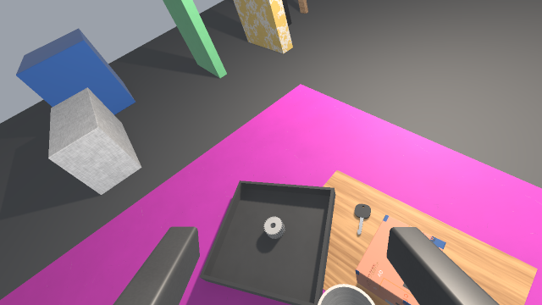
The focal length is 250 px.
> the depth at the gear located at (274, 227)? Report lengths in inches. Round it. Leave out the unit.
18
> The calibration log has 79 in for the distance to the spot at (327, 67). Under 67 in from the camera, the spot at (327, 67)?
No.
